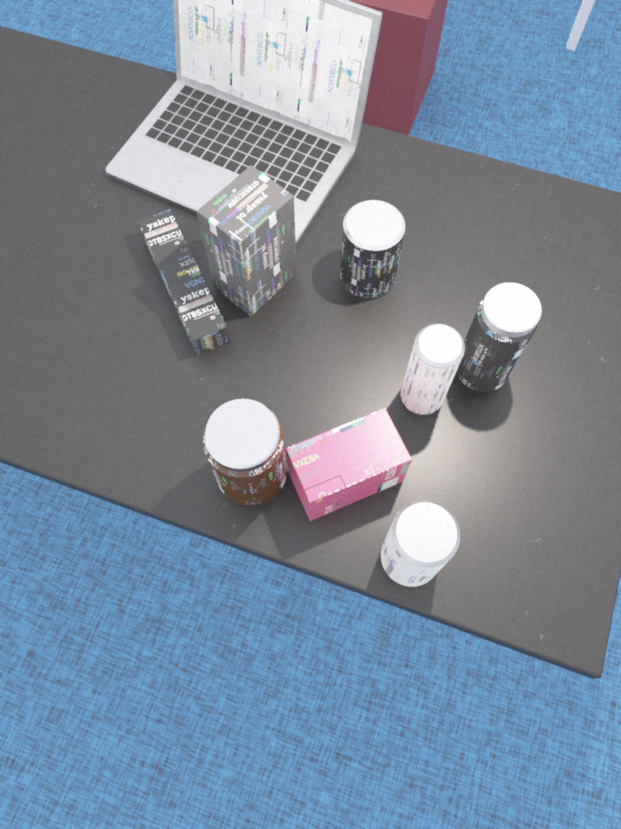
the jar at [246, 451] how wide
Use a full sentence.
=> The physical width of the jar at [246, 451] comes out to 8 cm.
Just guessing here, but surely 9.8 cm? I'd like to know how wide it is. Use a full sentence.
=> The physical width of the jar at [246, 451] comes out to 8 cm.
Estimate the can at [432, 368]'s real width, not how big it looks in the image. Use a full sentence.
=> The can at [432, 368] measures 4.9 cm across.
